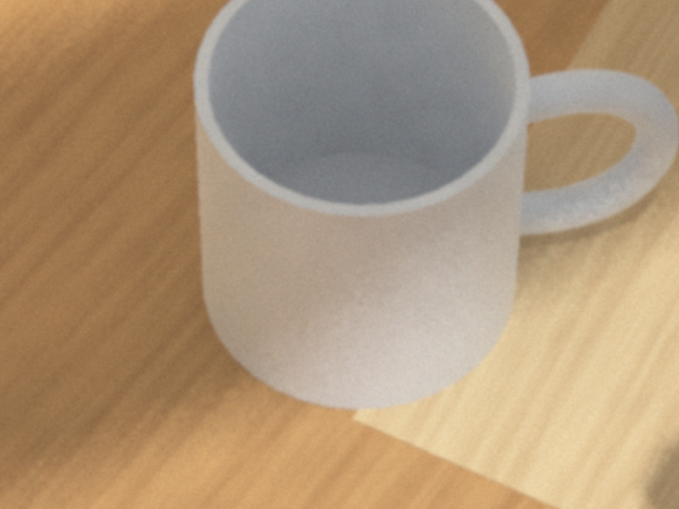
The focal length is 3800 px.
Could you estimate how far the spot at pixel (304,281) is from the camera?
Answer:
The distance from the camera to the spot at pixel (304,281) is 33.2 inches.
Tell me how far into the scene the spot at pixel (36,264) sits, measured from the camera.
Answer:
The distance from the camera to the spot at pixel (36,264) is 35.6 inches.
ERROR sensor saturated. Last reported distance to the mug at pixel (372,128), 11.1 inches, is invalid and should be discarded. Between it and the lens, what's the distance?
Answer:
The distance from the camera to the mug at pixel (372,128) is 35.8 inches.
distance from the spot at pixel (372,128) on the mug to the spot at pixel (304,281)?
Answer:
Measured in 3D, the distance from the spot at pixel (372,128) on the mug to the spot at pixel (304,281) is 3.1 inches.
